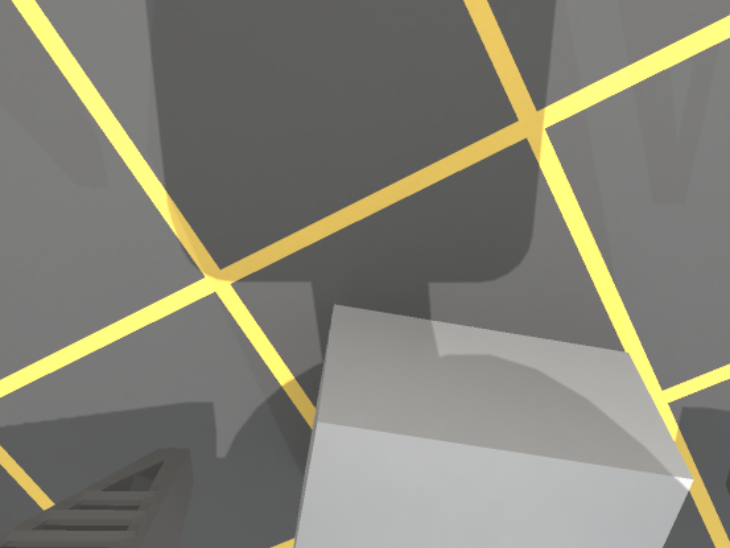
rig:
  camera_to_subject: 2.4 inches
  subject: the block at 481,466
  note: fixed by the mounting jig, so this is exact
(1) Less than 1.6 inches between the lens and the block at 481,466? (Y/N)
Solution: N
